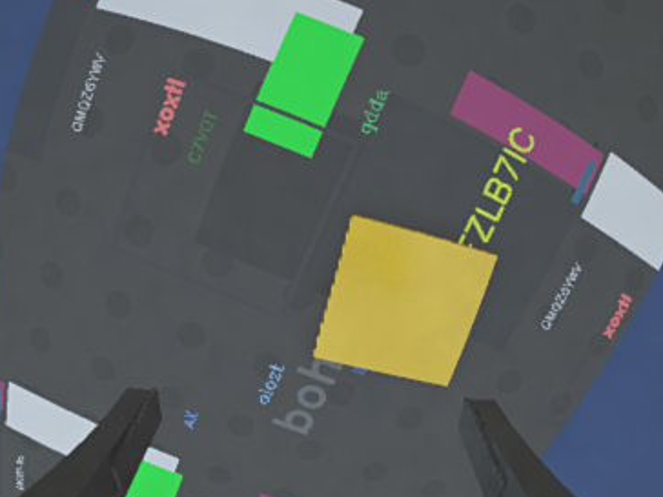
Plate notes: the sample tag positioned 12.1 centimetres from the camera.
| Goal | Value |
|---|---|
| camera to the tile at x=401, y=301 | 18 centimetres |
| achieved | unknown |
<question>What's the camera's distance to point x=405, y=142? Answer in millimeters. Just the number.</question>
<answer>167</answer>
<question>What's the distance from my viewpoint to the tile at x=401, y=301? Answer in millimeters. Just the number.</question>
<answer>177</answer>
